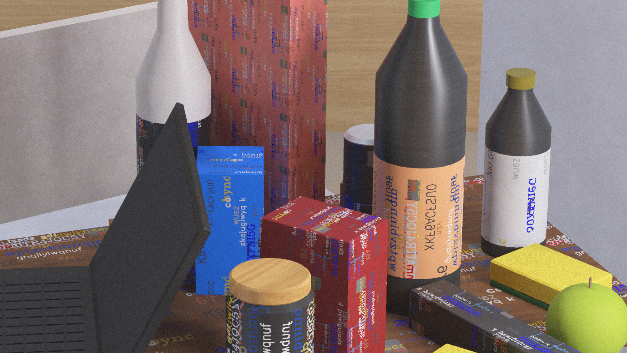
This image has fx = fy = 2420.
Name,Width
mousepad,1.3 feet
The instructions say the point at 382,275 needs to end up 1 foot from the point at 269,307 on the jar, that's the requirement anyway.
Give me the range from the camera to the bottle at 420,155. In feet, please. It's roughly 7.5 feet from the lens.
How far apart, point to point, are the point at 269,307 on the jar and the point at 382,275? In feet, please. Roughly 0.6 feet.
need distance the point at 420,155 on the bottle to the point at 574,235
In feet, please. Approximately 1.8 feet.
